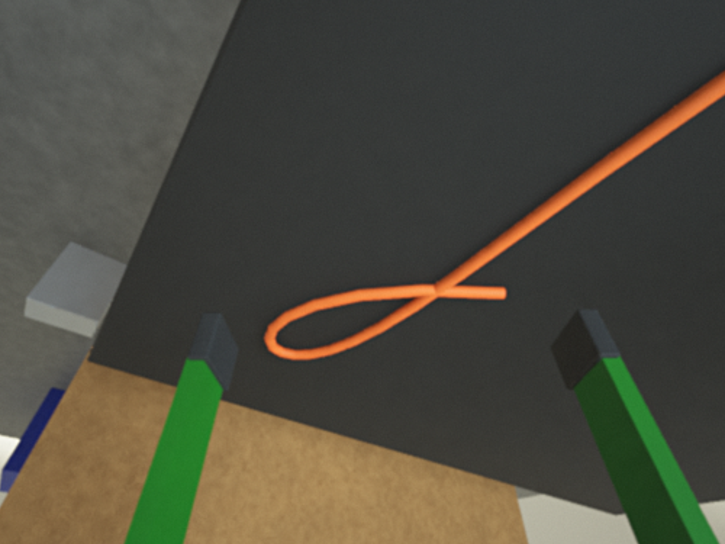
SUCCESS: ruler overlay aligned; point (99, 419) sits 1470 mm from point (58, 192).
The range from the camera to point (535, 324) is 269 mm.
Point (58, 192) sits 1495 mm from the camera.
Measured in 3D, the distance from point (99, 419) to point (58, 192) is 1470 mm.
